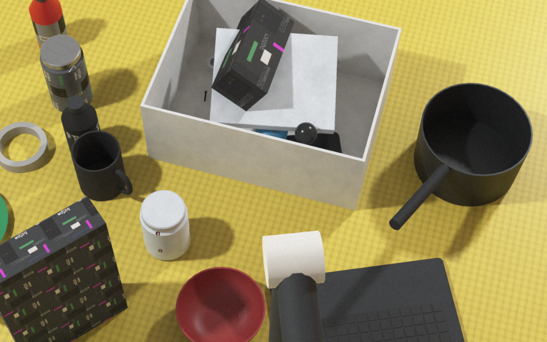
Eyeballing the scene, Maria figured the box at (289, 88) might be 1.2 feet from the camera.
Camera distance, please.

About 5.9 feet

